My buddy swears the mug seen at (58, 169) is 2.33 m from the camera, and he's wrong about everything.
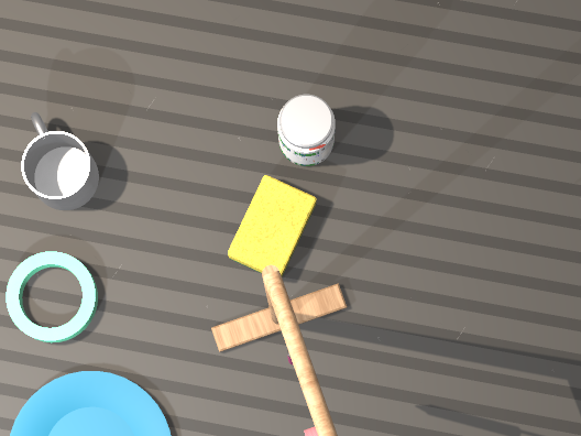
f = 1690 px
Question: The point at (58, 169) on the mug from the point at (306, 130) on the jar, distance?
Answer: 0.32 m

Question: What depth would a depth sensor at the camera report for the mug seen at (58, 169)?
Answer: 2.04 m

